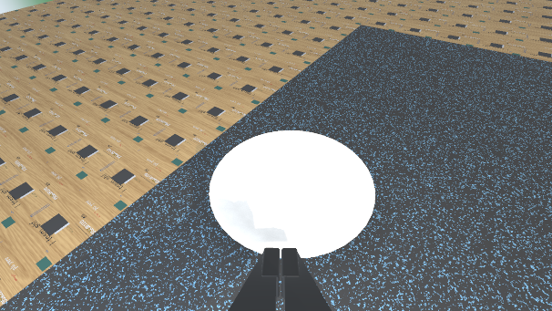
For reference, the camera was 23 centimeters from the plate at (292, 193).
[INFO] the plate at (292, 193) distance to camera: 23 centimeters
